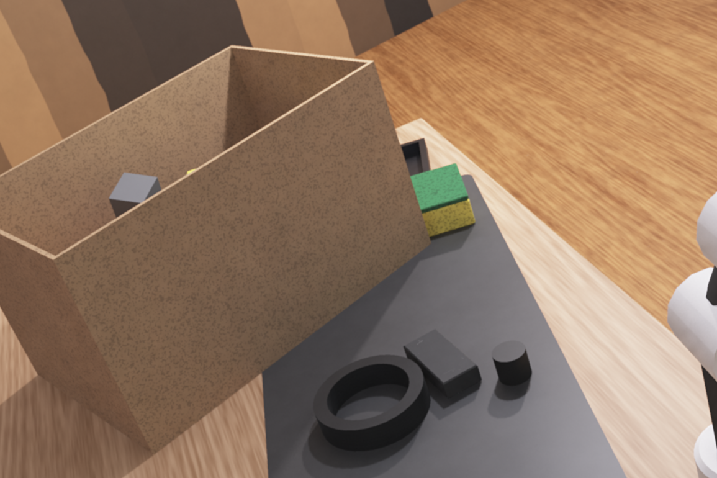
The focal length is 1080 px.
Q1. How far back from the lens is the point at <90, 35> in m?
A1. 3.466 m

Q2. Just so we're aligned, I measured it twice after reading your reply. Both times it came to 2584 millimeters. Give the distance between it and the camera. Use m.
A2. 2.584 m

